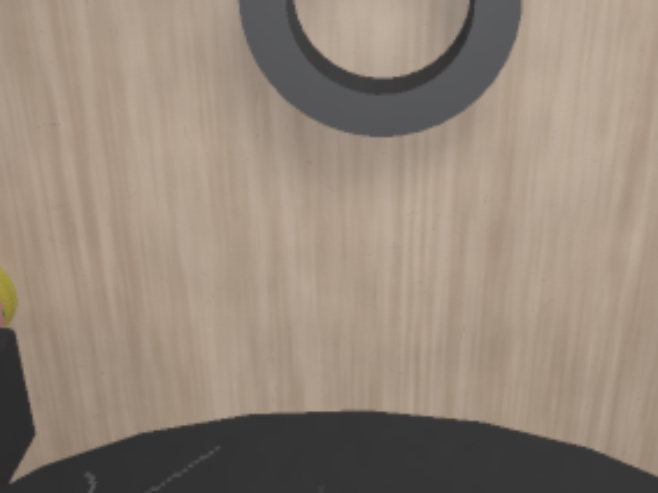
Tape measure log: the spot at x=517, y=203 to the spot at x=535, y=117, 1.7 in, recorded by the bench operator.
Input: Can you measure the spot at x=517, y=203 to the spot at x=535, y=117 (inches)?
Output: 1.7
